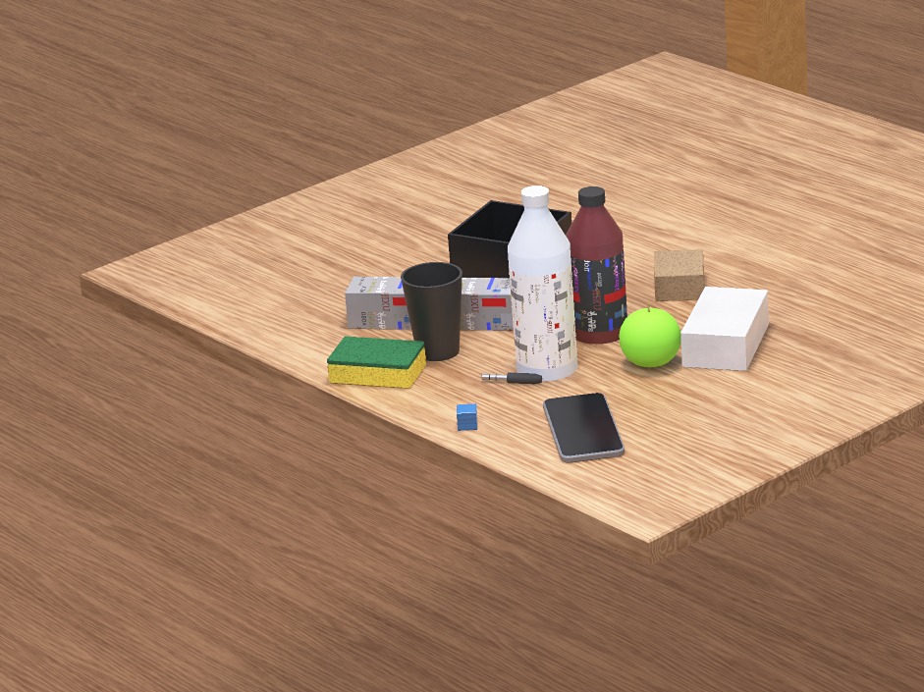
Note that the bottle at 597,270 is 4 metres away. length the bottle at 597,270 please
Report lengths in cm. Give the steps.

Depth ≈ 400.0 cm (your figure)
Endpoints: (589, 186), (604, 343)
Apparent size = √((604 − 589)² + (343 − 186)²) = 158 px
Focal length ≈ 3140 px
Physical size = depth × apparent size / focal length = 400.0 × 158 / 3140 = 20.1 cm
